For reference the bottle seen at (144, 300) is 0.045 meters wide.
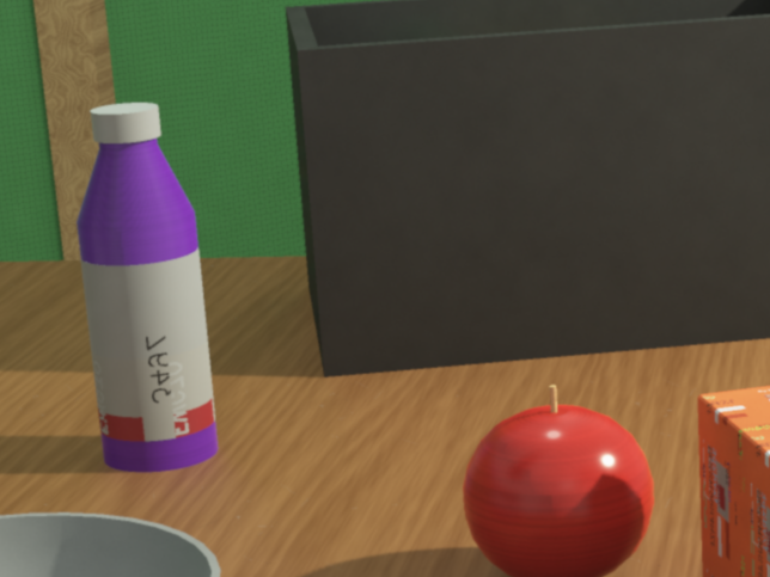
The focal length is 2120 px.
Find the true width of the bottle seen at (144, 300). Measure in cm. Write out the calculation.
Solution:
True size ~ 4.5 cm (as stated)
Answer: 4.5 cm
